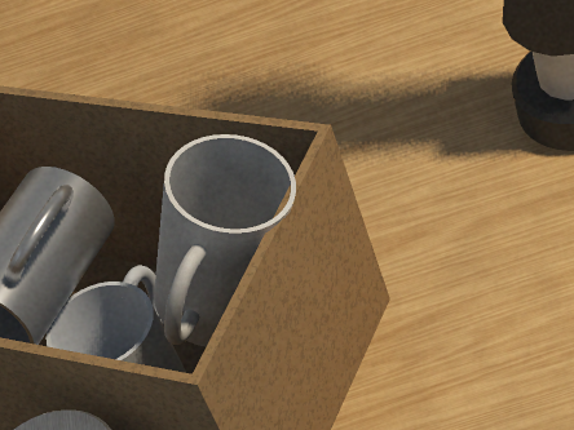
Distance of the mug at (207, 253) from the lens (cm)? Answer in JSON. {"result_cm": 104.3}
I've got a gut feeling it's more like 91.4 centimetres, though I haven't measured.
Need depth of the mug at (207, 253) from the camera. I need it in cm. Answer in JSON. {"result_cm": 104.3}
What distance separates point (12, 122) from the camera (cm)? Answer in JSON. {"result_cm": 120.8}
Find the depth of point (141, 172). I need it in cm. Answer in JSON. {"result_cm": 119.3}
